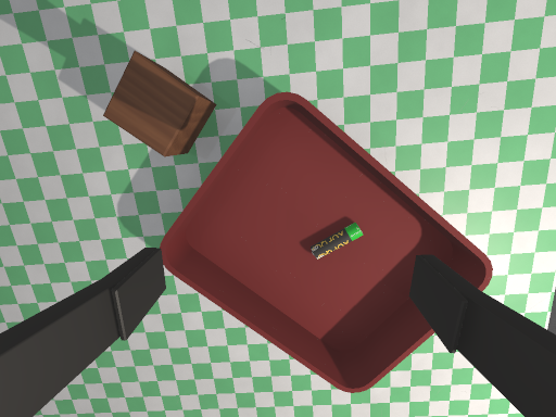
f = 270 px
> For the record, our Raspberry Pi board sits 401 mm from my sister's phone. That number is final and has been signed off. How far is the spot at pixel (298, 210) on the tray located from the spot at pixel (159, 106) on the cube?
approx. 146 mm
